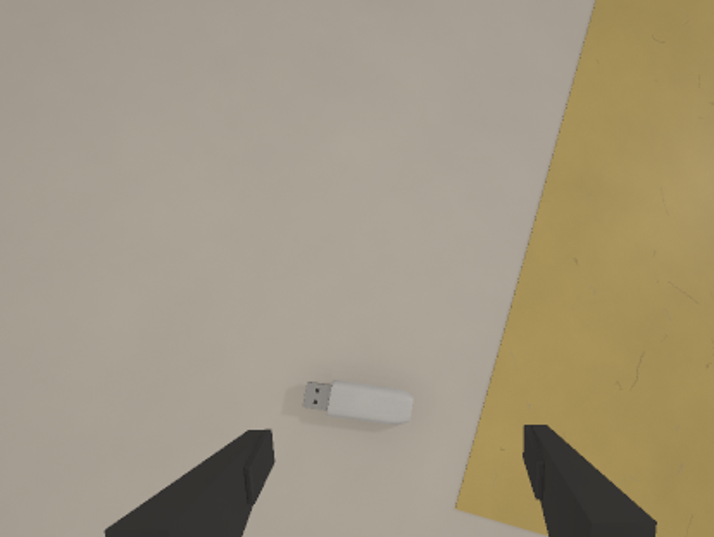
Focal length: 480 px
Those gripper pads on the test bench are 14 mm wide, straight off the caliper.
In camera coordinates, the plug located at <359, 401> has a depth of 238 mm.
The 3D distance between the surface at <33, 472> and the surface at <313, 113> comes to 214 mm.
